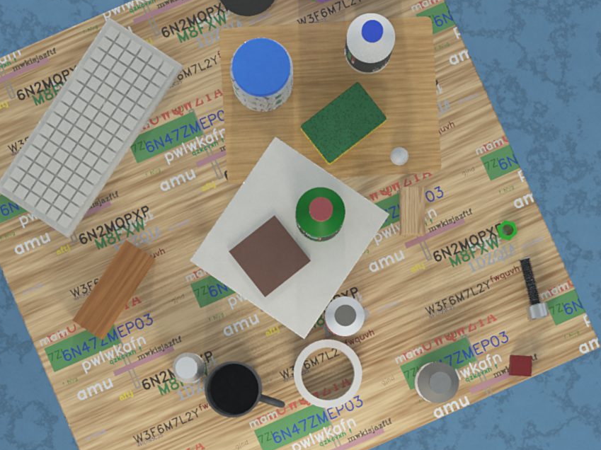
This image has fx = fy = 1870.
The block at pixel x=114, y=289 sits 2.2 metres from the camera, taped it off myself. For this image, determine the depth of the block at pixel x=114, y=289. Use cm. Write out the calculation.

Distance from the camera = 220.0 cm (your figure)
There's nothing to calculate: the depth is 220.0 cm.
